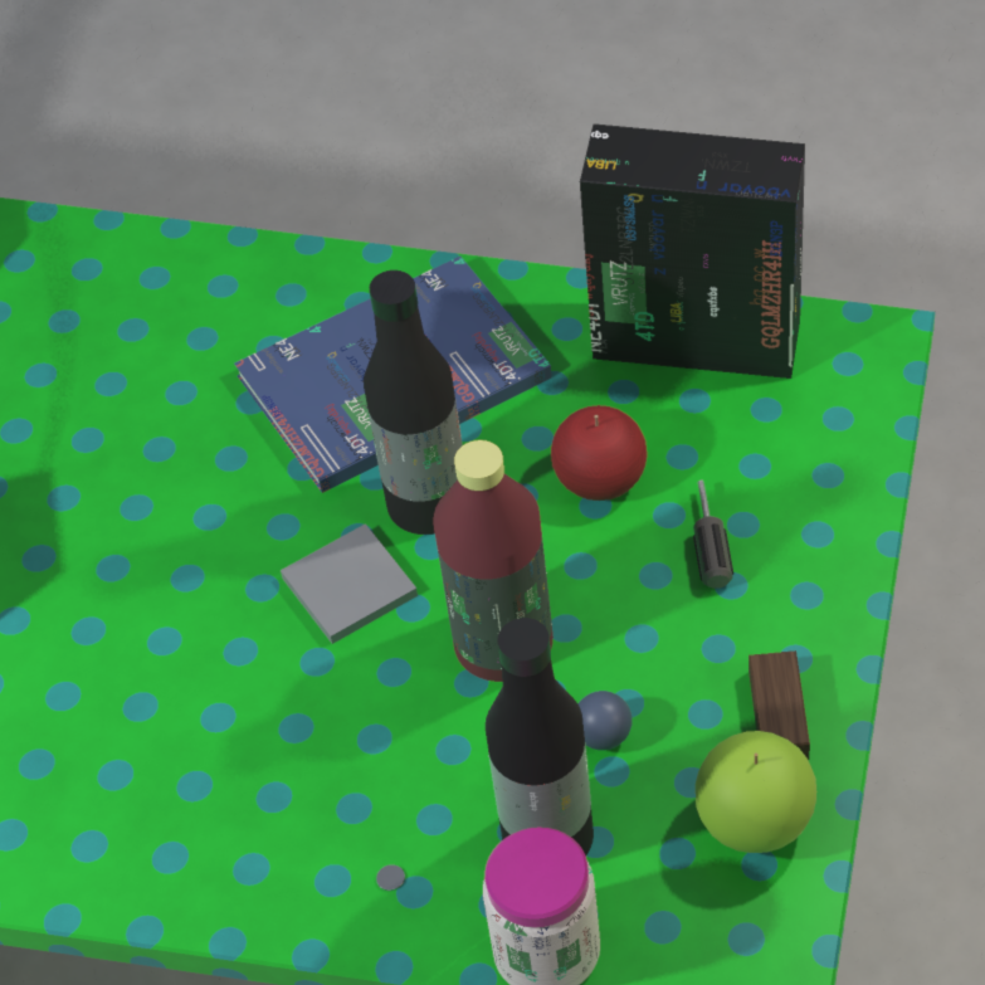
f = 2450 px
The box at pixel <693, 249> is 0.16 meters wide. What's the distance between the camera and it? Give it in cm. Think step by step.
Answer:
True span ~ 16.0 cm, as given
Edge pixels: (584, 241), (801, 261)
Apparent span = sqrt((801 - 584)**2 + (261 - 241)**2) = 218 px
Depth = focal length * true span / apparent span = 2450 * 16.0 / 218 = 179.8 cm
